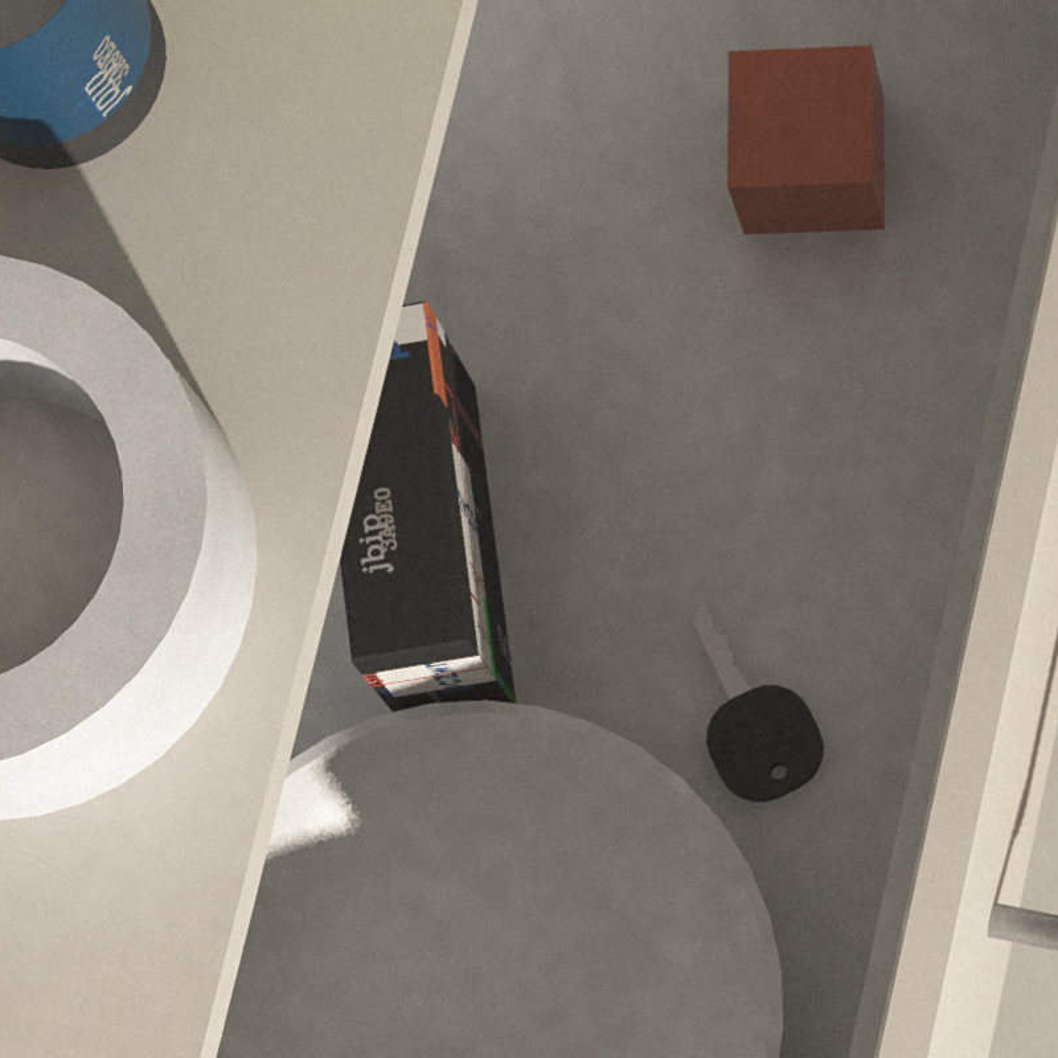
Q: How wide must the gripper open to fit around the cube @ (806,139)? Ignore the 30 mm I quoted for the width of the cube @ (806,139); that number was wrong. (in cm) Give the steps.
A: Distance from the camera ≈ 111.2 cm
Edge pixels: (727, 142), (883, 137)
Apparent size = √((883 - 727)² + (142 - 137)²) = 156 px
Focal length ≈ 4630 px
Physical size = distance from the camera · apparent size / focal length = 111.2 · 156 / 4630 = 3.7 cm
